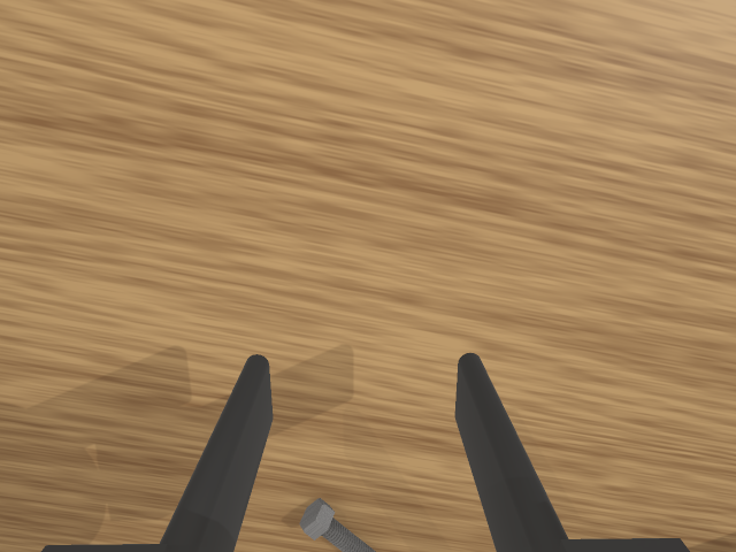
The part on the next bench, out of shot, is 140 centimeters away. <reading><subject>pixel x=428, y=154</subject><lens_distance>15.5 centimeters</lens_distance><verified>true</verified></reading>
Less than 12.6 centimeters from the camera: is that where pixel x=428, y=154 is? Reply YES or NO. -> NO
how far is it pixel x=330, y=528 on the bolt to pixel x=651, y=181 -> 17.1 centimeters
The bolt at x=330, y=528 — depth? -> 19.1 centimeters
